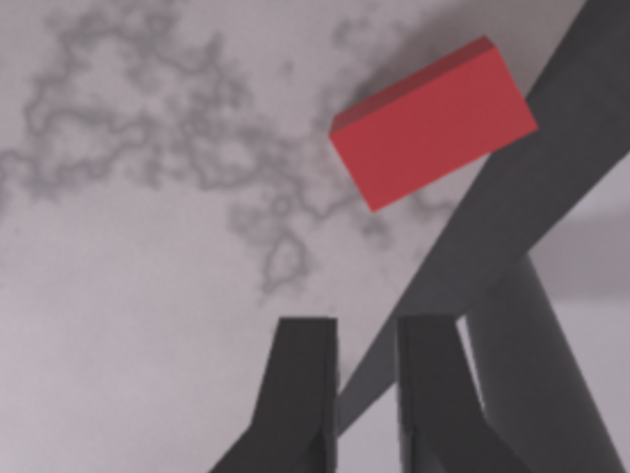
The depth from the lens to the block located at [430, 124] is 18.9 centimetres.
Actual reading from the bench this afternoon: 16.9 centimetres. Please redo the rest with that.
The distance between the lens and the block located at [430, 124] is 16.9 centimetres.
